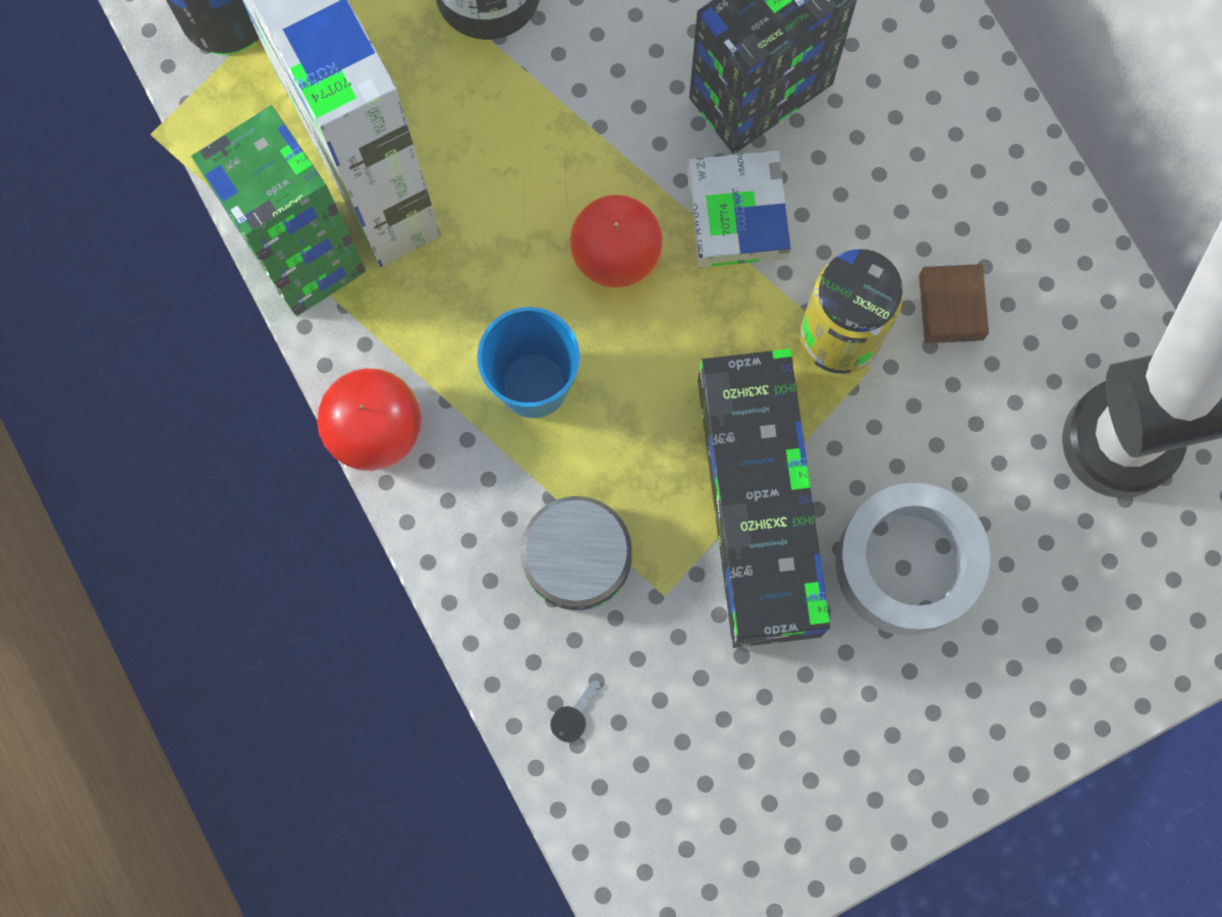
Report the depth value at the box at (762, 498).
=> 1.4m.
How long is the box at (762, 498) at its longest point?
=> 0.22m.
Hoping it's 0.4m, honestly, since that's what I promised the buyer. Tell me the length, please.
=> 0.22m.
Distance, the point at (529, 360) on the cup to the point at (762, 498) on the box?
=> 0.23m.
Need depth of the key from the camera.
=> 1.44m.
